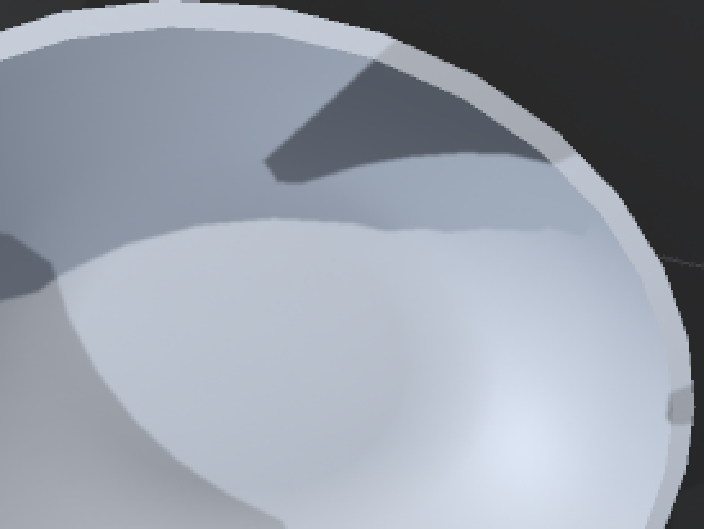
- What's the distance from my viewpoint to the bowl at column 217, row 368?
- Roughly 6.2 in.
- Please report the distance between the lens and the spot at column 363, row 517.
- Estimated at 6.8 in.
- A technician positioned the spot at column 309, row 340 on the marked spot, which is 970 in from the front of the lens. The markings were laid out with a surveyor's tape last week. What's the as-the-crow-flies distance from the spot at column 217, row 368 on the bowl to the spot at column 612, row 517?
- Around 2.8 in, point to point.
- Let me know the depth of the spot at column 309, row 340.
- About 6.1 in, going by the photo. Is 970 in a typo?
